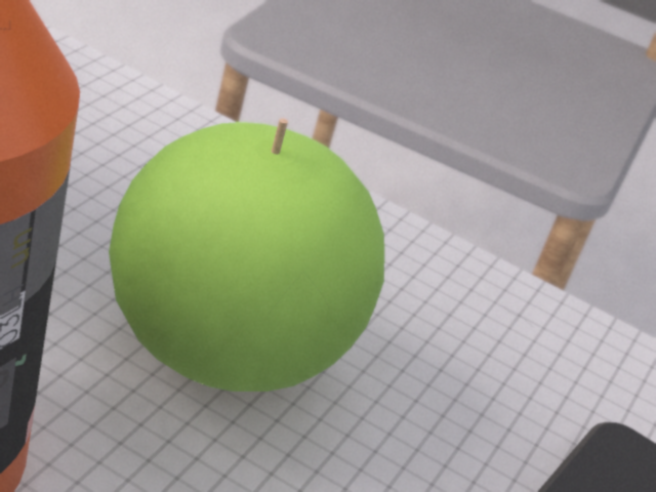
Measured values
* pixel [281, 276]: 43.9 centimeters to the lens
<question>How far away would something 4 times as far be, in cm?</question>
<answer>175.6 centimeters</answer>
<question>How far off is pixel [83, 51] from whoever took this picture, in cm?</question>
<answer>68.2 centimeters</answer>
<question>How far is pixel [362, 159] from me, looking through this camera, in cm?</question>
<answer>277.5 centimeters</answer>
